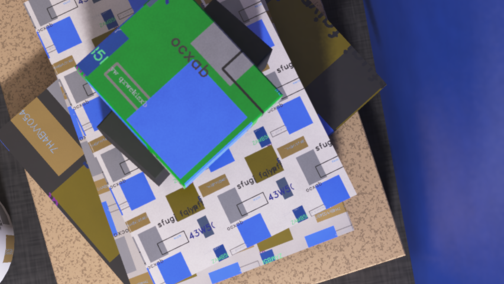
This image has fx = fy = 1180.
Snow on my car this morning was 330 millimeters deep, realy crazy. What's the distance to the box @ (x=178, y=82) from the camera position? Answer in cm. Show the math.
True size: about 8.7 cm
Edge pixels: (123, 22), (234, 142)
Size in pixels = sqrt((234 - 123)^2 + (142 - 22)^2) = 163 px
Depth = focal length * true size / size in pixels = 1180 * 8.7 / 163 = 63.0 cm
